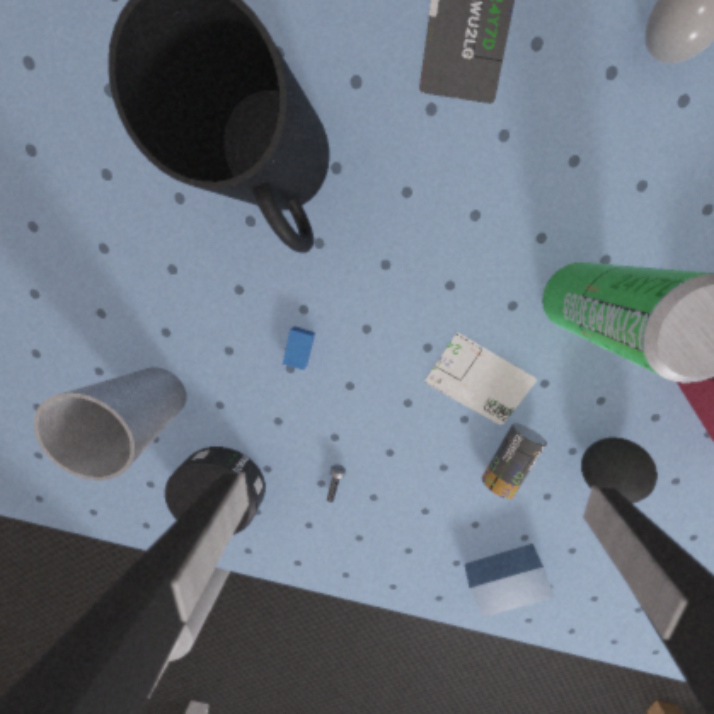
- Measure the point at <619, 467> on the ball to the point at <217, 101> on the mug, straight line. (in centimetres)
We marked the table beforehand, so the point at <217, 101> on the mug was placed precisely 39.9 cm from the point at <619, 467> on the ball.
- 39.9 cm
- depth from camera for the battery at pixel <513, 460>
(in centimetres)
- 29.4 cm
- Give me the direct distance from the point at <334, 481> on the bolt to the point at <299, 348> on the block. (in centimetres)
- 13.6 cm
